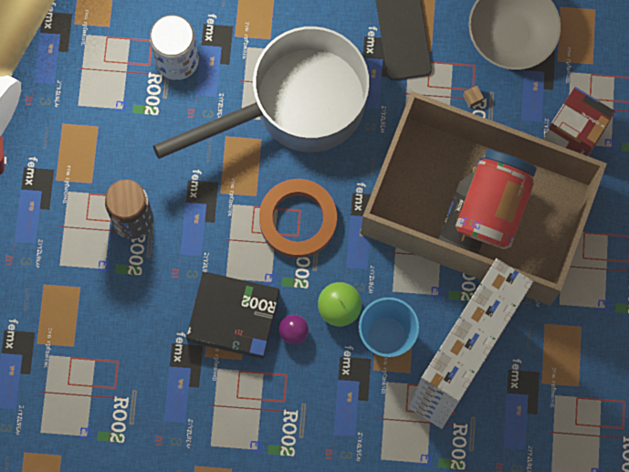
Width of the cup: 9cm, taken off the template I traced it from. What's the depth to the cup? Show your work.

True size ≈ 9.0 cm (as stated)
Edge pixels: (359, 327), (418, 327)
Apparent size = 418 − 359 = 59 px
Focal length ≈ 1920 px
Distance = focal length × true size / apparent size = 1920 × 9.0 / 59 = 292.9 cm
